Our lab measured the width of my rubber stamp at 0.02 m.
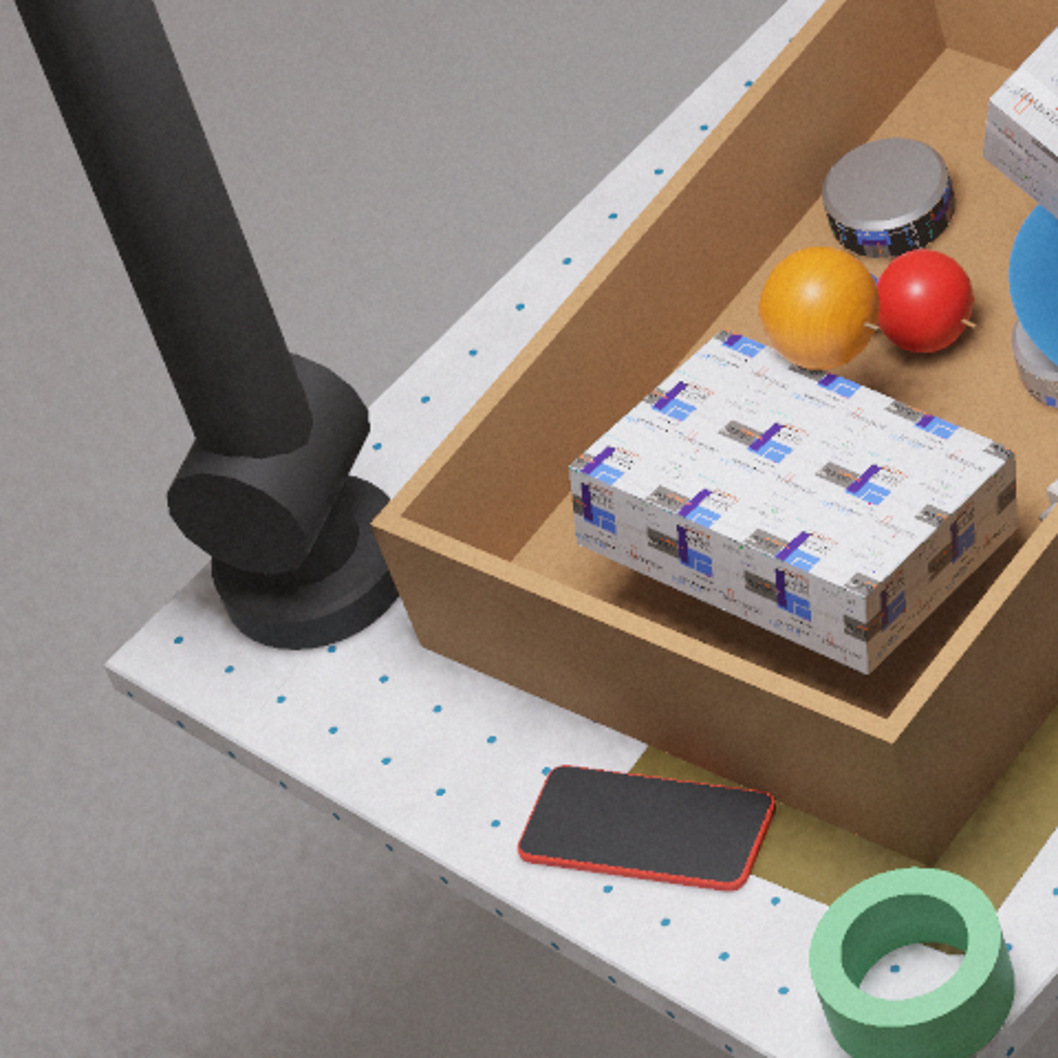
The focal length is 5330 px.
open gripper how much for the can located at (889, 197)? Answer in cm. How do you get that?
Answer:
Depth ~ 350.8 cm
Endpoints: (830, 217), (949, 178)
Apparent size = sqrt((949 - 830)**2 + (217 - 178)**2) = 125 px
Physical size = depth * apparent size / focal length = 350.8 * 125 / 5330 = 8.2 cm
